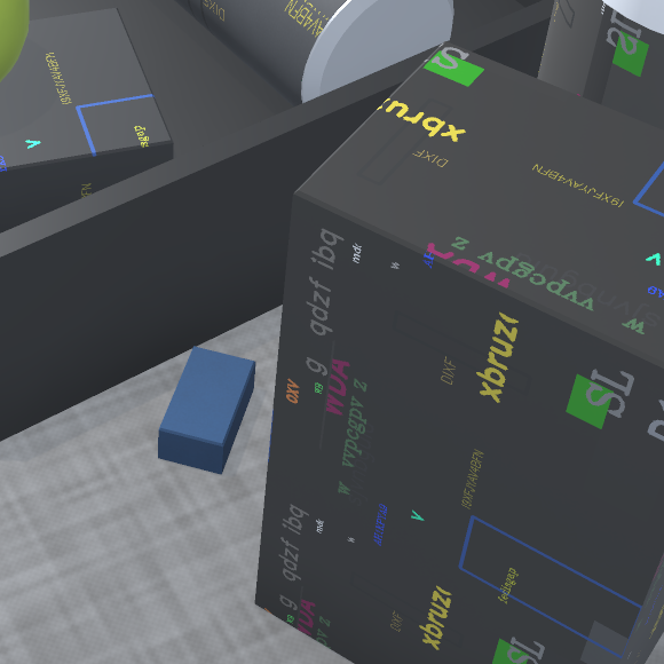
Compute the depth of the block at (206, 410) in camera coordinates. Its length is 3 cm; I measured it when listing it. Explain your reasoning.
Actual size ≈ 3.0 cm, as given
Endpoints: (185, 464), (226, 355)
Size in pixels = √((226 - 185)² + (464 - 355)²) = 116 px
Focal length ≈ 1640 px
Depth = focal length · actual size / size in pixels = 1640 · 3.0 / 116 = 42.4 cm
